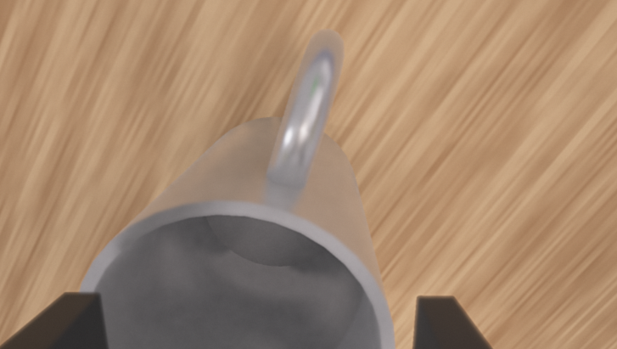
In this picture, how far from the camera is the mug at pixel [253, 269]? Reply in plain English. 0.191 metres from the camera.
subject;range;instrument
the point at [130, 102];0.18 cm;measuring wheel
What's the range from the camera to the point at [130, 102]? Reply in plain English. About 0.18 metres, going by the photo. Is 0.18 cm a typo?
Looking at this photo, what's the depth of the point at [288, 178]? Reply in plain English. Its depth is about 0.096 metres.
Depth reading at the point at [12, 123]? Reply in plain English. 0.184 metres.
